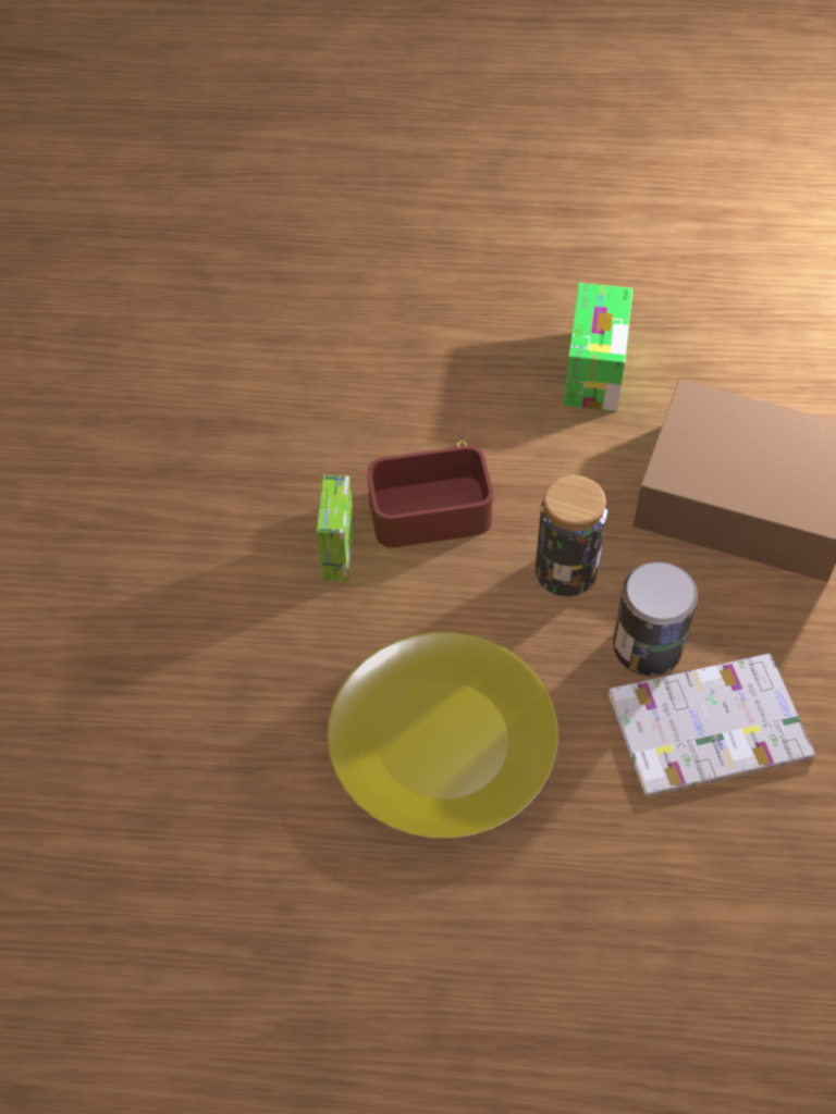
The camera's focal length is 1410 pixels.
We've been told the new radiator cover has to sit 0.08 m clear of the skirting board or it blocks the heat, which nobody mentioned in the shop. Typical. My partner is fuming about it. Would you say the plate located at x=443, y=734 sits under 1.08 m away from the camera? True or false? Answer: False
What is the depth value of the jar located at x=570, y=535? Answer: About 1.43 m
